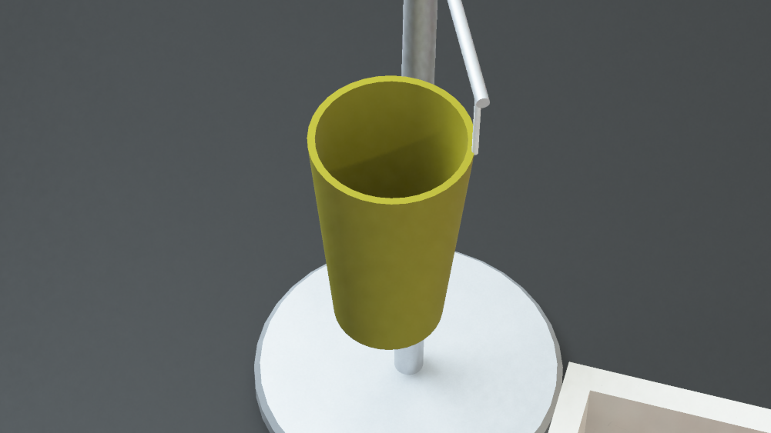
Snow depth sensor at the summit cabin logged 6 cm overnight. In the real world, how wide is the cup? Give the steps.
Depth ≈ 105.4 cm
Endpoints: (319, 216), (463, 208)
Size in the image = √((463 − 319)² + (216 − 208)²) = 144 px
Focal length ≈ 2700 px
Physical size = depth × size in the image / focal length = 105.4 × 144 / 2700 = 5.6 cm
